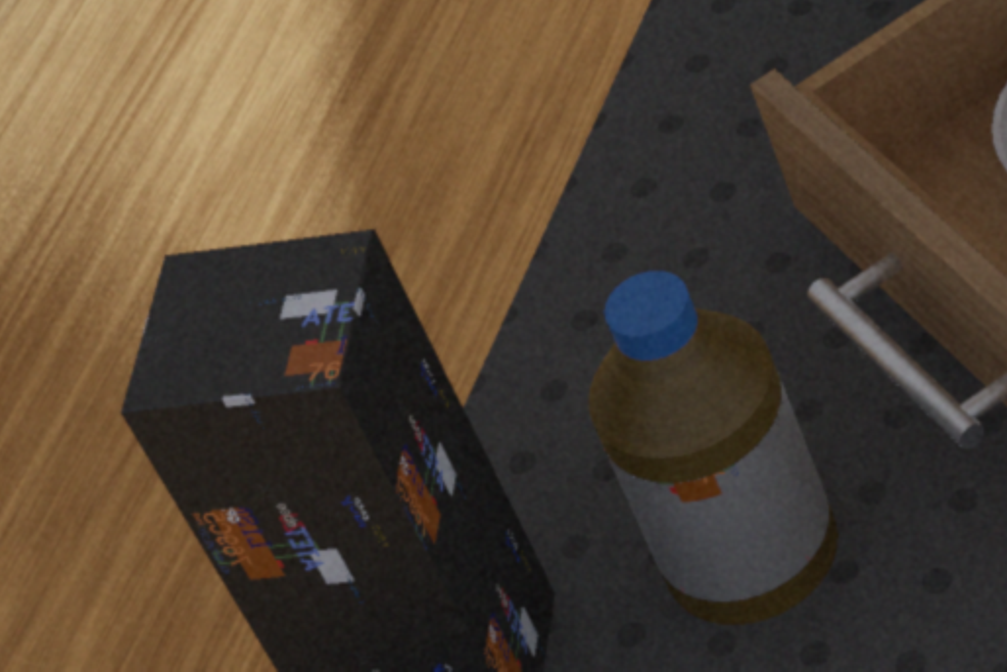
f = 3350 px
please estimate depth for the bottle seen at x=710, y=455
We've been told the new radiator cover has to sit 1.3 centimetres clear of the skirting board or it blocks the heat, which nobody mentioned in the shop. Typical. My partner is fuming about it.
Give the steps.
Actual span ≈ 6.6 cm
Opposite edges: (620, 480), (792, 411)
Span in pixels = √((792 − 620)² + (480 − 411)²) = 185 px
Depth = focal length × actual span / span in pixels = 3350 × 6.6 / 185 = 119.5 cm
